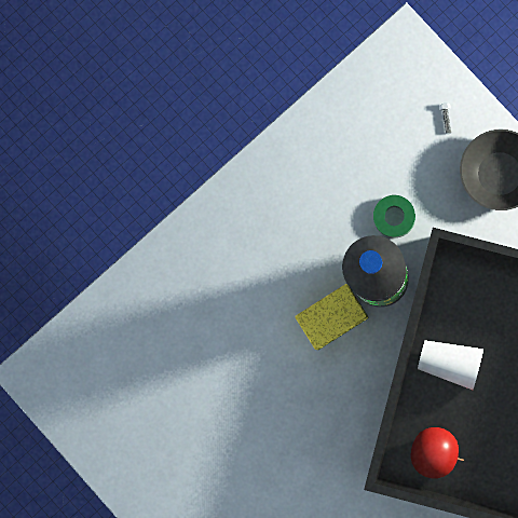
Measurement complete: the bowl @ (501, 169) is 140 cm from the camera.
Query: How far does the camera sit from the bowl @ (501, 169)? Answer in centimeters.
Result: 140
